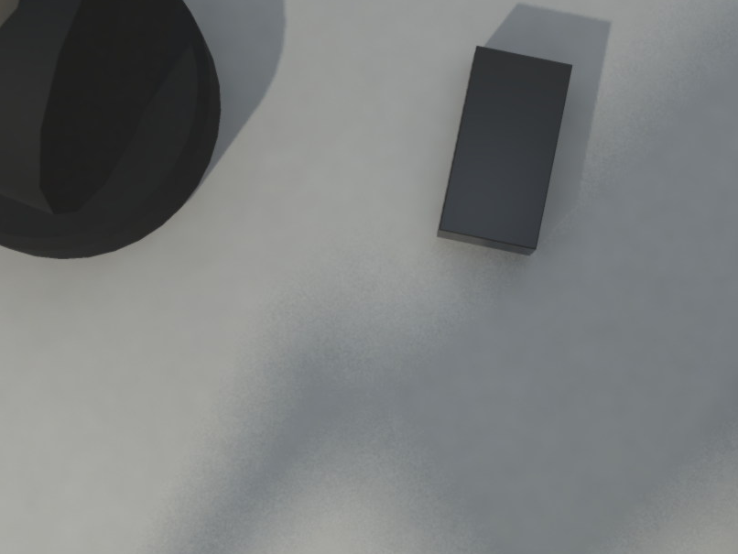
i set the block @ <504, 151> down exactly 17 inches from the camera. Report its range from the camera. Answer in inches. 17
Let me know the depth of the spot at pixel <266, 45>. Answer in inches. 18
